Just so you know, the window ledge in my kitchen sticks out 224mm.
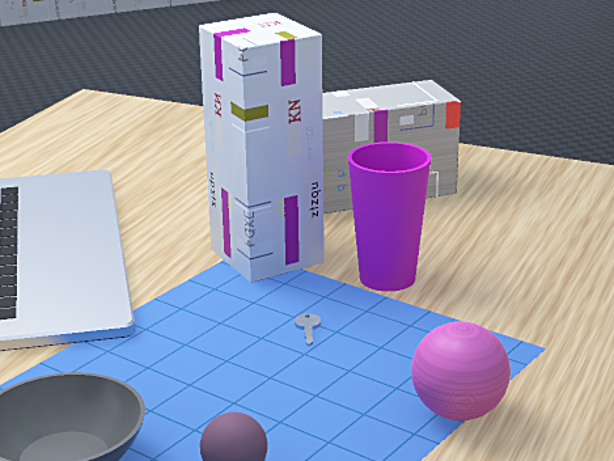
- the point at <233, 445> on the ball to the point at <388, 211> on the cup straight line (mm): 283
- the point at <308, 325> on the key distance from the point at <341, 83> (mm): 2534
